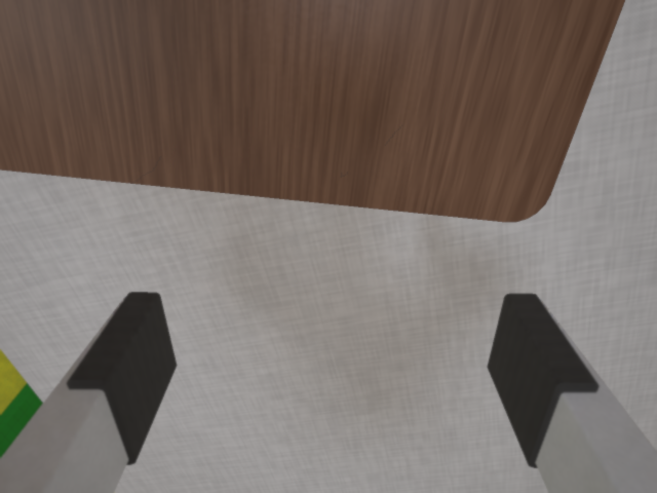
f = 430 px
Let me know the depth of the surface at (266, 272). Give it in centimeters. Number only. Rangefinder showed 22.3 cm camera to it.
22.3
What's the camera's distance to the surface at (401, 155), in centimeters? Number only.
18.9
